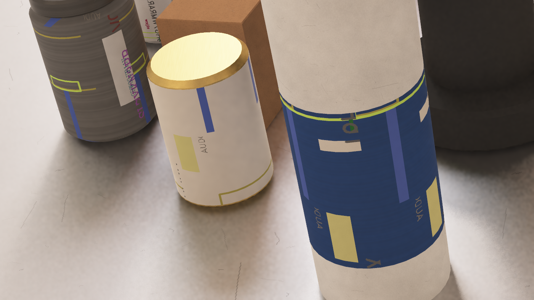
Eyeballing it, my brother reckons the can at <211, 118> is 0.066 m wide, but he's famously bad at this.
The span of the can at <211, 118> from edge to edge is 0.073 m.
